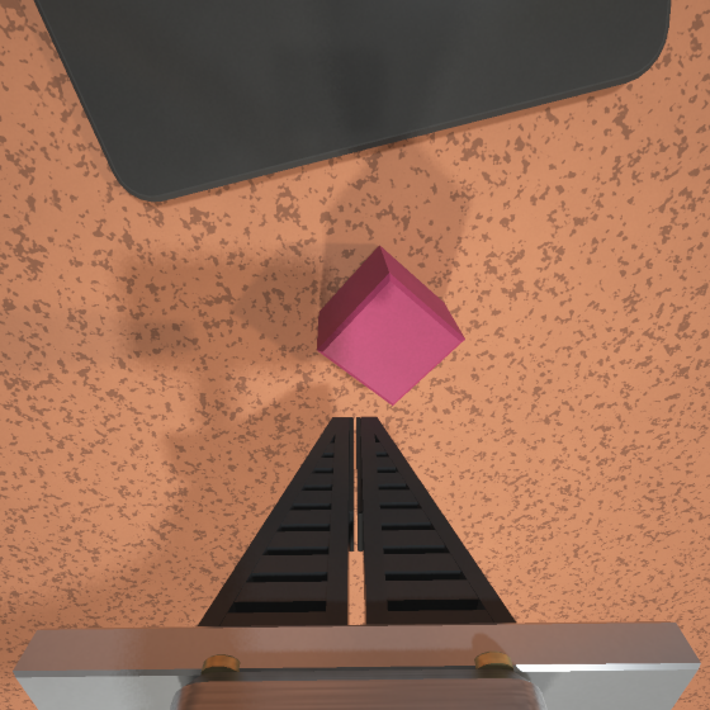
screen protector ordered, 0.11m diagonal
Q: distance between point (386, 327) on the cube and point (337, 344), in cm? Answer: 1.4
